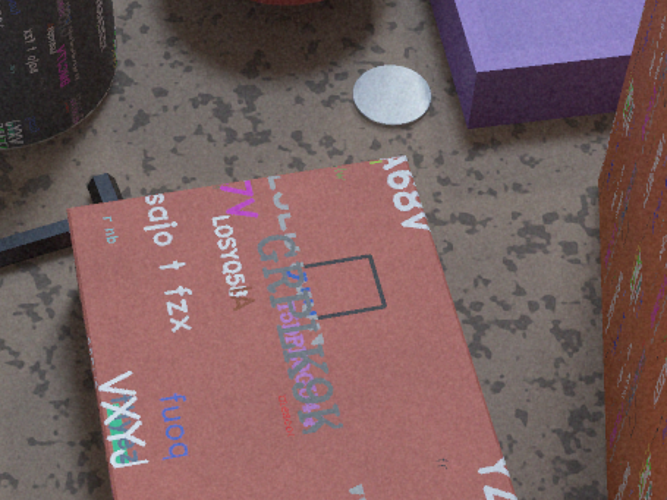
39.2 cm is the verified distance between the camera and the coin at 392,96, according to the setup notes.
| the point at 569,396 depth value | 34.8 cm |
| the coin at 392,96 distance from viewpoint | 39.2 cm |
